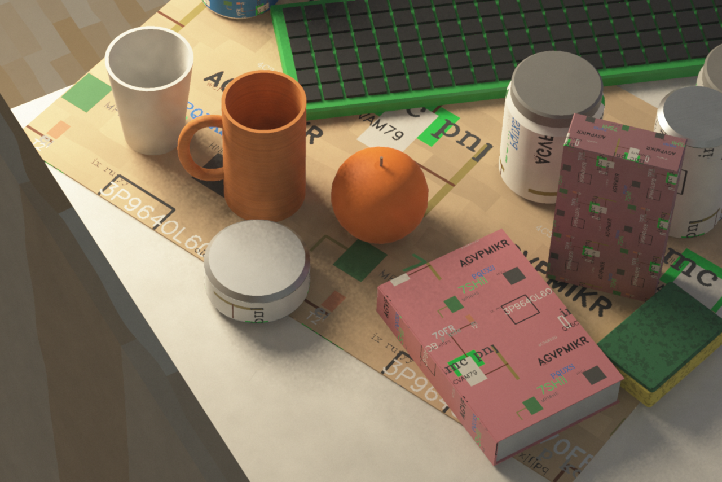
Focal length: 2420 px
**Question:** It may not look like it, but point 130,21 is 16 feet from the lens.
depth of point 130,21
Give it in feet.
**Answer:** 16 feet

